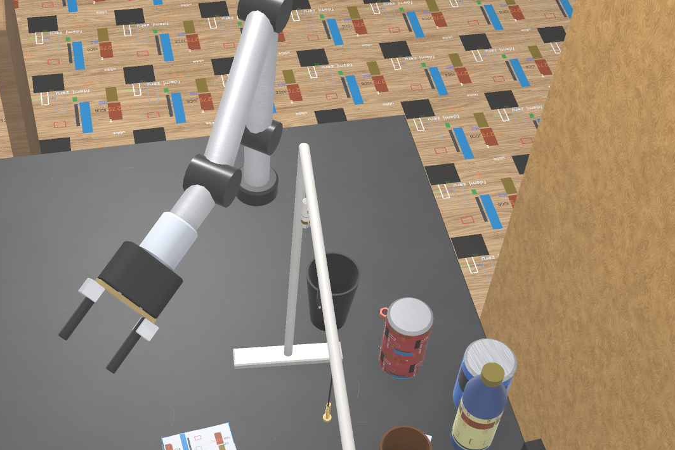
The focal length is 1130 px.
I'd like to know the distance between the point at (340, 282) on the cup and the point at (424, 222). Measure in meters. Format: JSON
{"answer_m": 0.23}
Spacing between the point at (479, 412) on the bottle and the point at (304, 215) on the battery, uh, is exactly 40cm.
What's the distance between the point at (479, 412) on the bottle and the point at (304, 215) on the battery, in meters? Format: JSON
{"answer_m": 0.4}
